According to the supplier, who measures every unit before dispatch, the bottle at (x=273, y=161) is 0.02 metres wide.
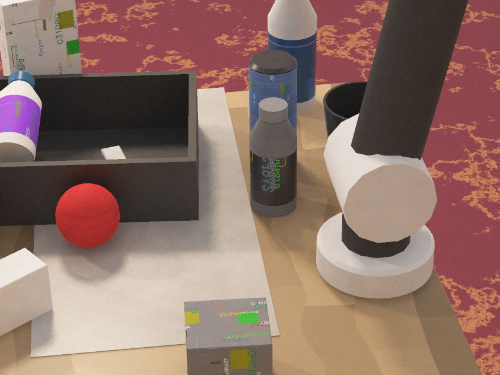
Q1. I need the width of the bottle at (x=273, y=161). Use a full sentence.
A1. The span of the bottle at (x=273, y=161) from edge to edge is 0.02 metres.

